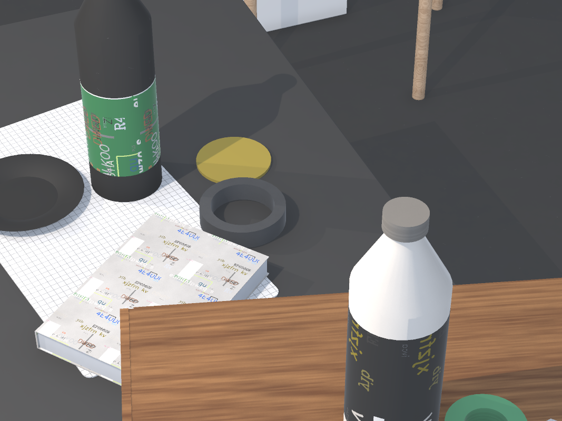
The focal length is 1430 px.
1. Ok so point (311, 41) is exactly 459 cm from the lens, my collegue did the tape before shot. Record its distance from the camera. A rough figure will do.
459 cm
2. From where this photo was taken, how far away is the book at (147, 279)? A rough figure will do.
about 218 cm
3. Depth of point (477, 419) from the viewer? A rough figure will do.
about 141 cm
